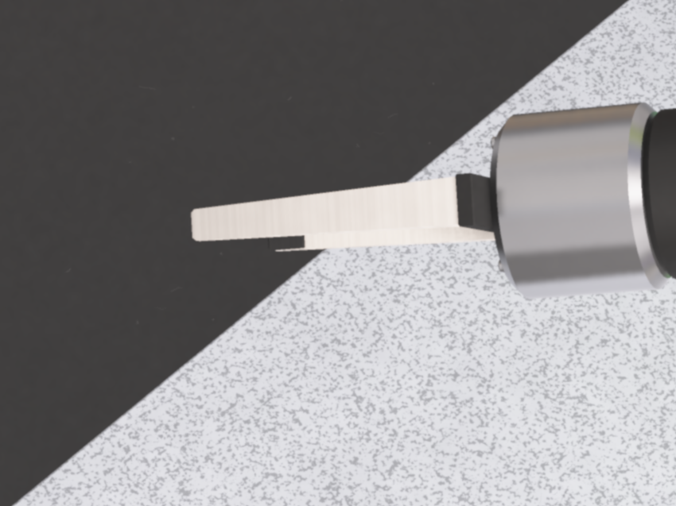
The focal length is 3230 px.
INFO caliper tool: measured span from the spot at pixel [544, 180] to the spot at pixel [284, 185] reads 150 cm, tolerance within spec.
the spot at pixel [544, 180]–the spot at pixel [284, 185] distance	150 cm.
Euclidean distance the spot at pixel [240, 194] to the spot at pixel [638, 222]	150.8 cm.
